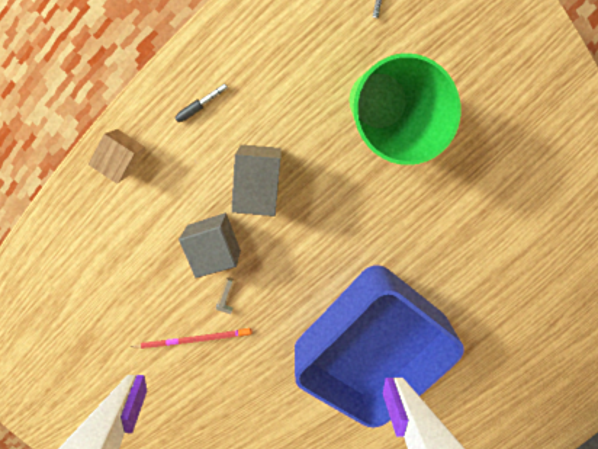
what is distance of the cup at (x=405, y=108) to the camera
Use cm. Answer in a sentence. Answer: In camera coordinates, the cup at (x=405, y=108) has a depth of 39.6 centimetres.
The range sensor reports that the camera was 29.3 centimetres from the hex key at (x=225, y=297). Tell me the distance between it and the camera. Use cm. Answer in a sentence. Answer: The range from the camera to the hex key at (x=225, y=297) is 29.3 centimetres.
